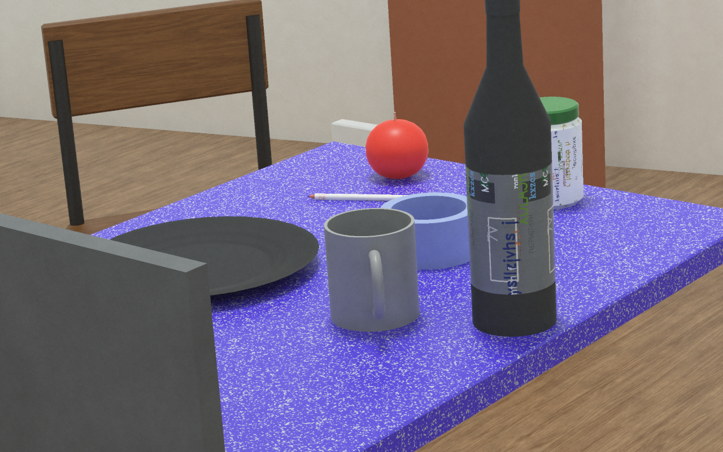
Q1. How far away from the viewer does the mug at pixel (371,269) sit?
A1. 5.1 feet

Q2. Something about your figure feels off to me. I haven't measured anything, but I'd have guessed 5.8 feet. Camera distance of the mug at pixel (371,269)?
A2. 5.1 feet

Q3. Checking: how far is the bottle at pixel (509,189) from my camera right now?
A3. 5 feet

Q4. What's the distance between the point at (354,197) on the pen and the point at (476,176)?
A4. 1.5 feet

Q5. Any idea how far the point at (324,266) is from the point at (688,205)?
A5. 1.3 feet

